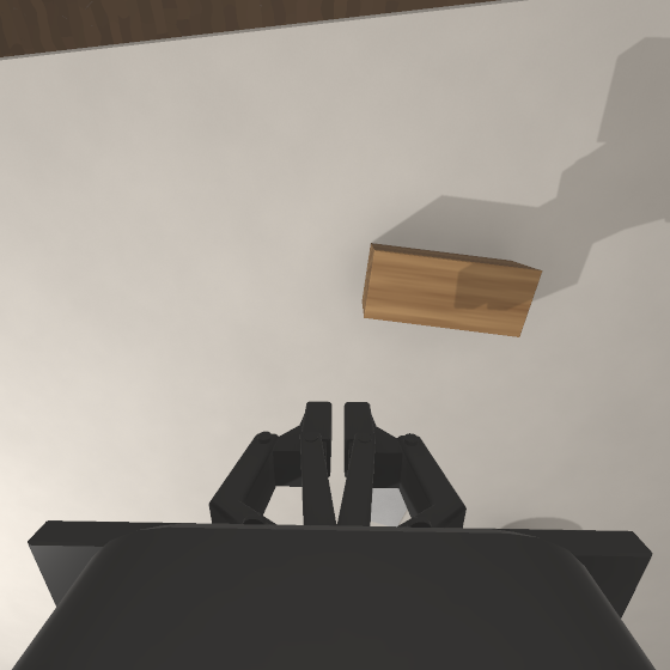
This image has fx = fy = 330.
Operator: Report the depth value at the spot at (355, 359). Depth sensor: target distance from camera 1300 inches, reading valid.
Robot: I think there's been a mix-up: it looks like 8.8 inches, not 1300 inches.
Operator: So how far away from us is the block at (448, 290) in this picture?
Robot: Roughly 6.7 inches
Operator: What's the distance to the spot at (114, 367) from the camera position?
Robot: Roughly 9.3 inches
